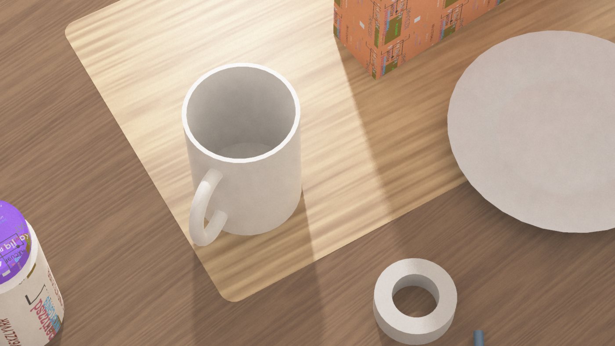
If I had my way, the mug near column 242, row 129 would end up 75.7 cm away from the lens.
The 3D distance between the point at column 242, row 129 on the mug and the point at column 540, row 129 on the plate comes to 22 cm.
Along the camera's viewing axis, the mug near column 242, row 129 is 91.9 cm out.
